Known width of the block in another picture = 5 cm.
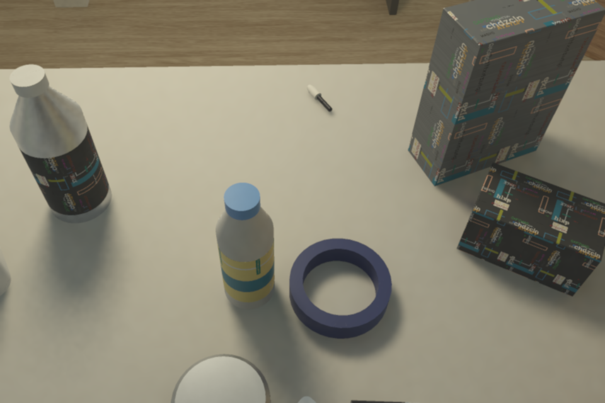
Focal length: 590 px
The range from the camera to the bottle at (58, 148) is 56 cm.
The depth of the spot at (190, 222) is 66 cm.
